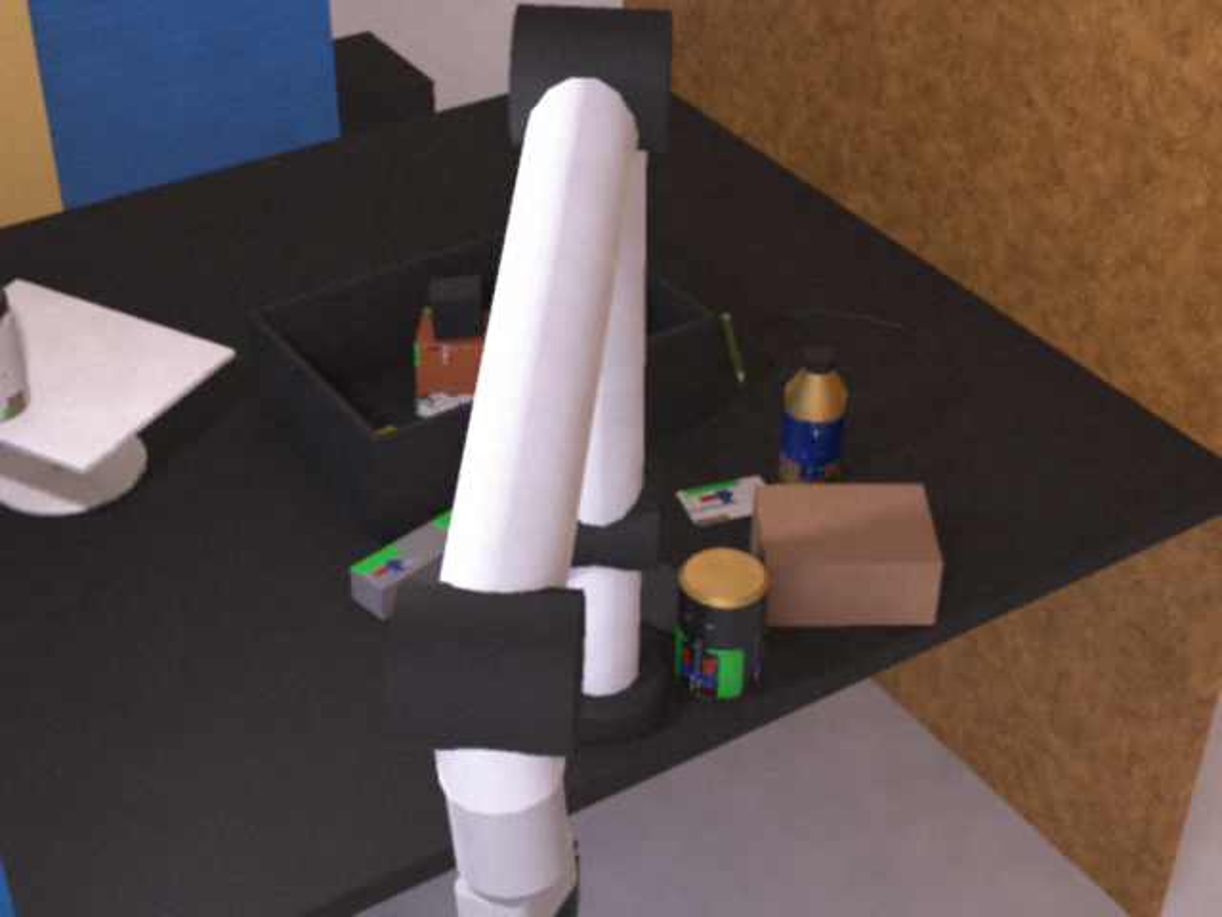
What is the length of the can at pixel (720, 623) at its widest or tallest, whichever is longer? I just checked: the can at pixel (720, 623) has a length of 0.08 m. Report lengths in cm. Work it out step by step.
Real size ≈ 8.0 cm (from the question)
There's nothing to calculate: the length is 8.0 cm.
